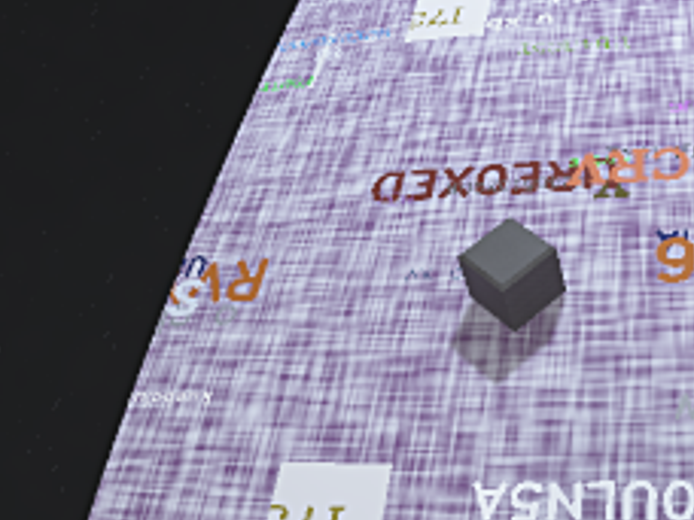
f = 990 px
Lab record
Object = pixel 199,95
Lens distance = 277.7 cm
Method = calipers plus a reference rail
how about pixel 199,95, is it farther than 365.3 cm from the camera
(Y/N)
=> N
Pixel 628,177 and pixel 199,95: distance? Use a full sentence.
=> From pixel 628,177 to pixel 199,95 it is 239.1 cm.
